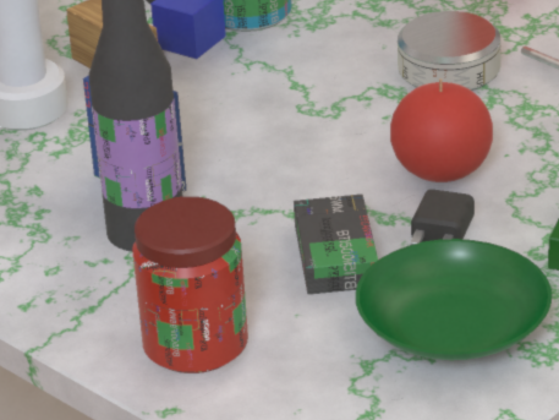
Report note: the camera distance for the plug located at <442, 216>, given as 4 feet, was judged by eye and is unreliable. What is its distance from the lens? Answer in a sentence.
It's roughly 5.5 feet from the lens.
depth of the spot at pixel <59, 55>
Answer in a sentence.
The camera is 6.4 feet from the spot at pixel <59, 55>.
